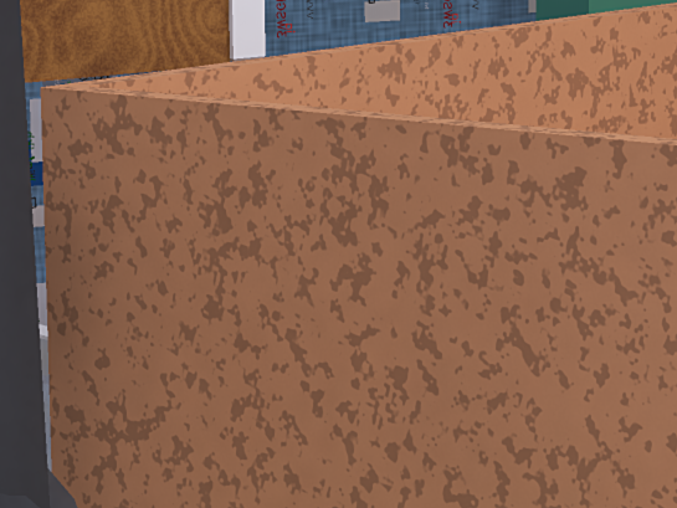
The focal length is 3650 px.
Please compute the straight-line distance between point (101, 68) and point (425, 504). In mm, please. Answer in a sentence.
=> The distance is about 302mm.
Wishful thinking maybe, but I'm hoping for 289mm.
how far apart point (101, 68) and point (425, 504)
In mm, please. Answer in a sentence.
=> My estimate is 302mm.
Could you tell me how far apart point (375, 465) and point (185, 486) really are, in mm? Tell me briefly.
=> Estimated: 65mm.
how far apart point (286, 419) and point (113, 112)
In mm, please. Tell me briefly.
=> 91mm
